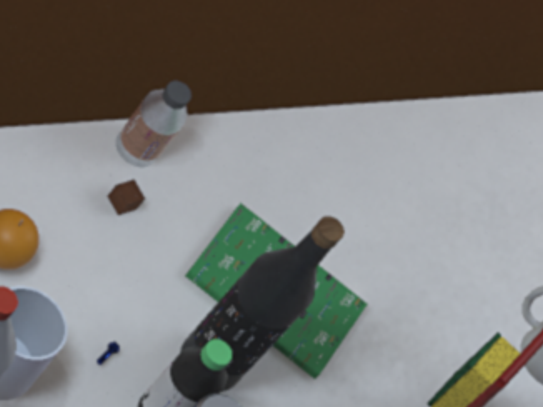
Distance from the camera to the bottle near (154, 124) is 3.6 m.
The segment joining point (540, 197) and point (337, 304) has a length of 0.4 m.
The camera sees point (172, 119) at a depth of 3.6 m.
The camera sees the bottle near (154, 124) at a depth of 3.6 m.
